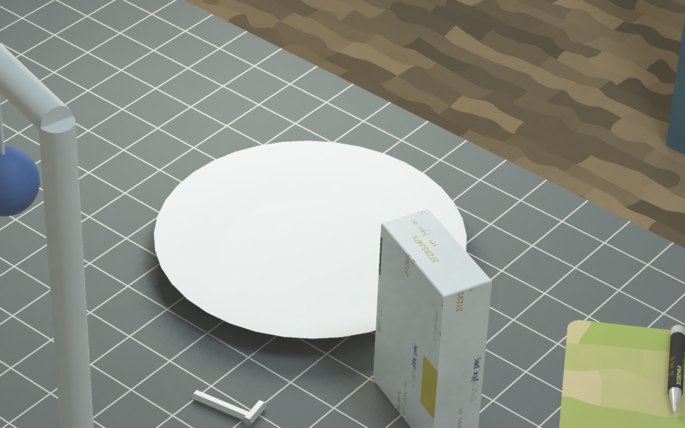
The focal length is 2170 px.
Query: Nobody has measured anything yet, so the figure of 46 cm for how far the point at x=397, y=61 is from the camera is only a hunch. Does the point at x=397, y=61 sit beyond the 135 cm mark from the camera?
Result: Yes.
